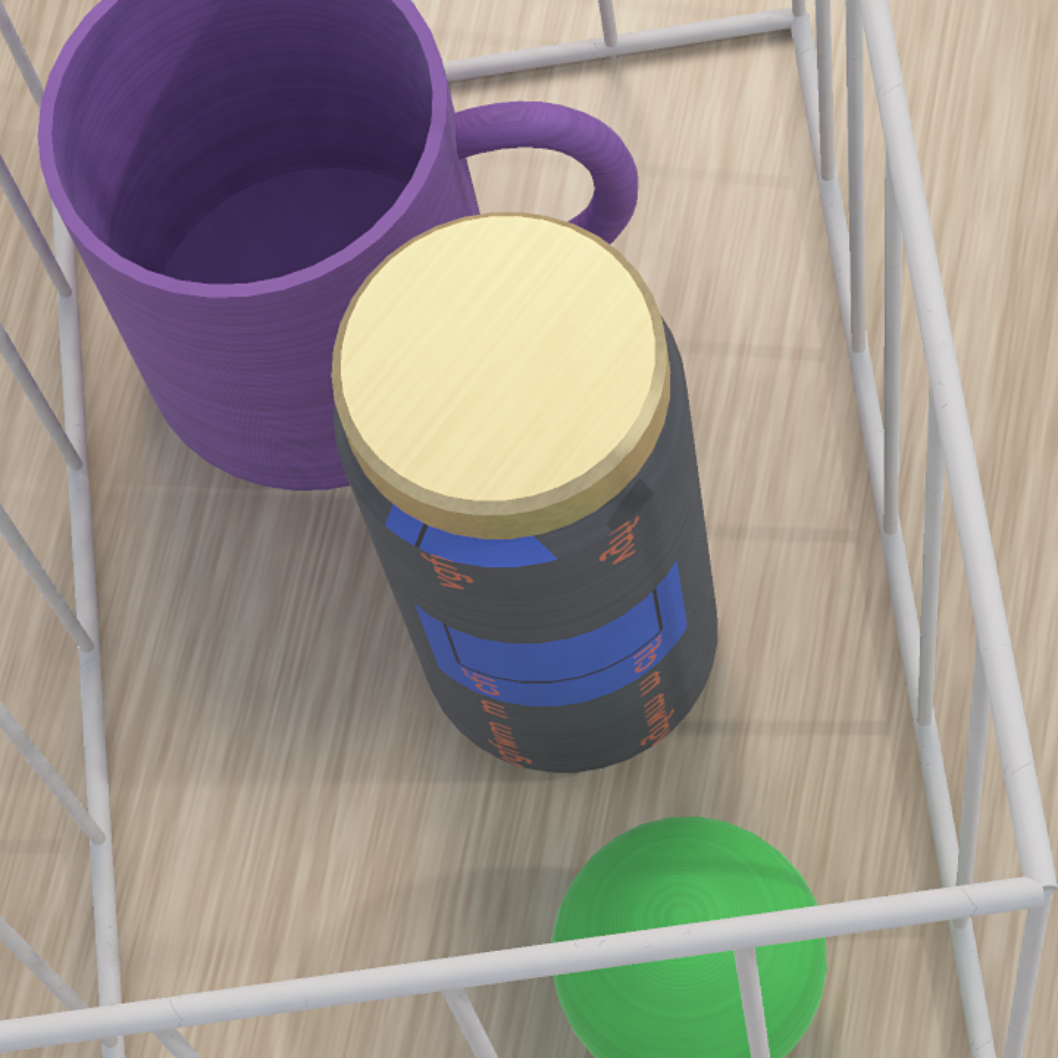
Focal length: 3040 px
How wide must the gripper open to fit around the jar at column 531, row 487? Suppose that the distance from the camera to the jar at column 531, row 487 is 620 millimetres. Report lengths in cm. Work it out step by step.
Depth ≈ 62.0 cm (given)
Opposite edges: (362, 515), (697, 470)
Apparent size = √((697 - 362)² + (515 - 470)²) = 338 px
Actual size = depth · apparent size / focal length = 62.0 · 338 / 3040 = 6.9 cm
